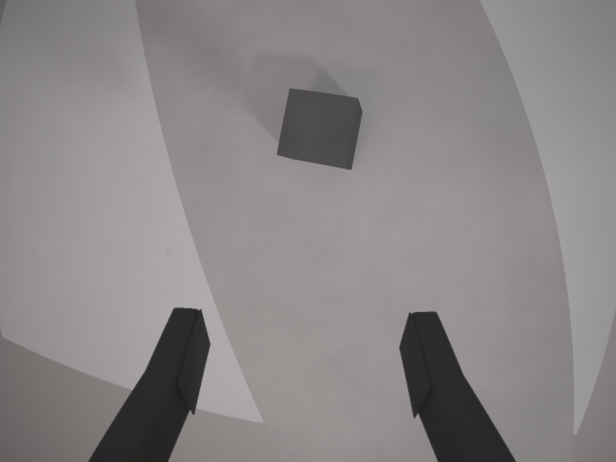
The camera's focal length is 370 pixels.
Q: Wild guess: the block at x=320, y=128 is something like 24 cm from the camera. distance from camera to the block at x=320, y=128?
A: 19.5 cm.
